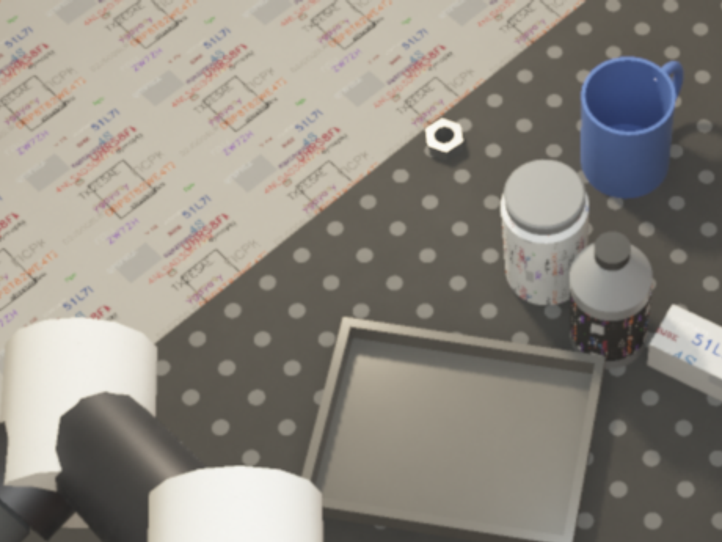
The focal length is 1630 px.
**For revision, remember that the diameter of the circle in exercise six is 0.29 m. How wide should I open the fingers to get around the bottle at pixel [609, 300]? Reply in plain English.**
Somewhere near 0.07 m.

